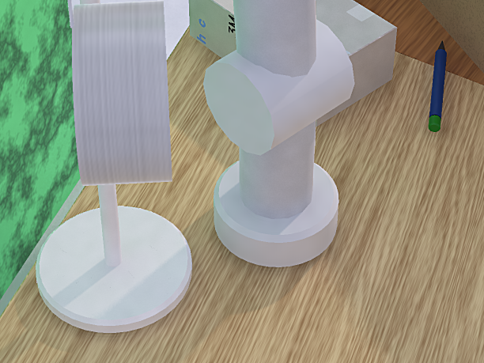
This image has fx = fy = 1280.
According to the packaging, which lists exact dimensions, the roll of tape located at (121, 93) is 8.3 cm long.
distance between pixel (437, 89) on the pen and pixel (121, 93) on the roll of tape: 45.6 cm
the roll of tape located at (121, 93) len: 8.3 cm
